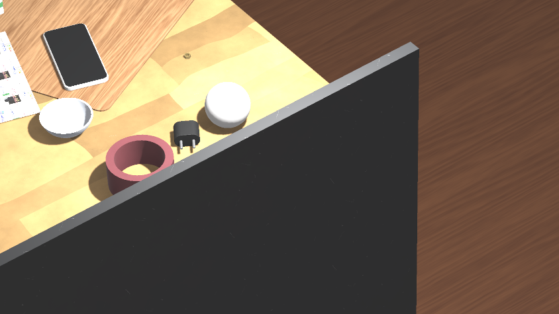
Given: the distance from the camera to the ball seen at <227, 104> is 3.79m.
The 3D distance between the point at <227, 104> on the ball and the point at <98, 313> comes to 0.46m.
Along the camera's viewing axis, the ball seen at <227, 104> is 3.79m out.
